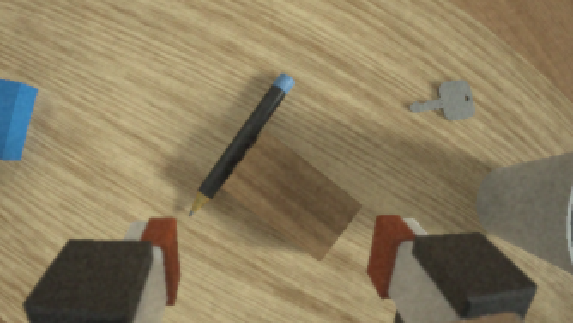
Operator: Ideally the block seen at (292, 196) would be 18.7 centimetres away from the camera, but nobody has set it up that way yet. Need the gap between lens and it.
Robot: 21.4 centimetres
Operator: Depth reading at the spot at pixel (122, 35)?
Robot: 23.1 centimetres
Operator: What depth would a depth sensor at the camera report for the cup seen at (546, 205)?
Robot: 16.4 centimetres
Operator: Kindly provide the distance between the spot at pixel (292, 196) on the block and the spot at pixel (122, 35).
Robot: 15.6 centimetres
